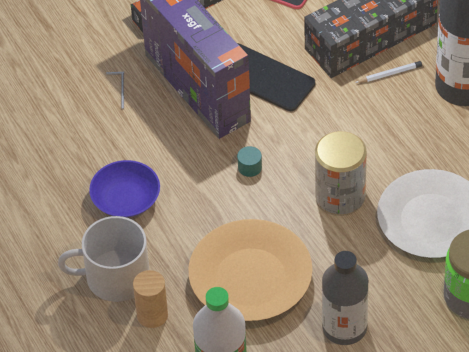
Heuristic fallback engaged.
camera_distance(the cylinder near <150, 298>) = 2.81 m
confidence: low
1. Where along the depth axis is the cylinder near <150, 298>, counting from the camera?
3 m
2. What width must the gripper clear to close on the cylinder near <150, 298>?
0.04 m
